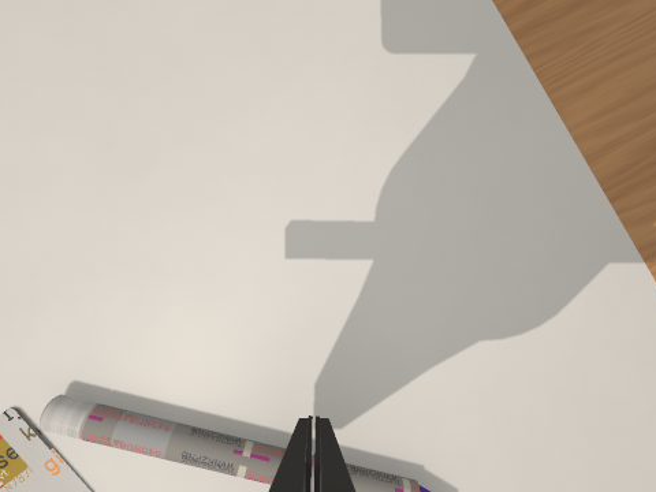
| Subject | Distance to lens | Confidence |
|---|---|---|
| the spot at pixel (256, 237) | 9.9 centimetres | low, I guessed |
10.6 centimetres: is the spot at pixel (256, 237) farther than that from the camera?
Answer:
yep
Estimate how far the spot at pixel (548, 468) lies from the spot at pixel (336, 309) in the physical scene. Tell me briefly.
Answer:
roughly 9.6 centimetres
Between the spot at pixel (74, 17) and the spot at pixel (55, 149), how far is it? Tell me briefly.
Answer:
~4.2 centimetres
